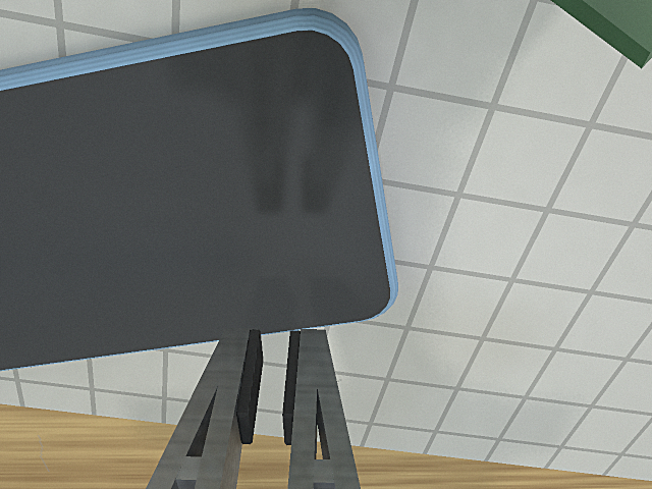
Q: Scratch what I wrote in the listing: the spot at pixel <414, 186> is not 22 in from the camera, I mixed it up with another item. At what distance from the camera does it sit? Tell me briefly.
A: Roughly 4.8 in.
